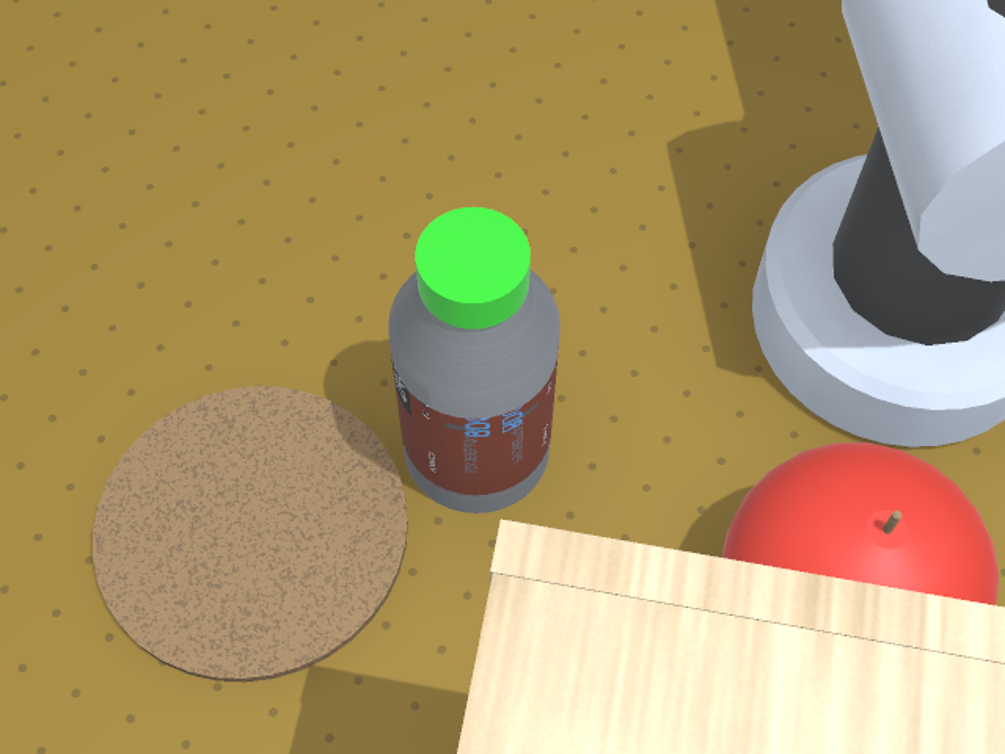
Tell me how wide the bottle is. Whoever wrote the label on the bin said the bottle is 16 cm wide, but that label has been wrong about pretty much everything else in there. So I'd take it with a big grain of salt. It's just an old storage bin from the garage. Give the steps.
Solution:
Distance from the camera ≈ 38.6 cm
Endpoints: (393, 360), (556, 360)
Apparent size = 556 − 393 = 163 px
Focal length ≈ 1380 px
Physical size = distance from the camera × apparent size ÷ focal length = 38.6 × 163 ÷ 1380 = 4.6 cm
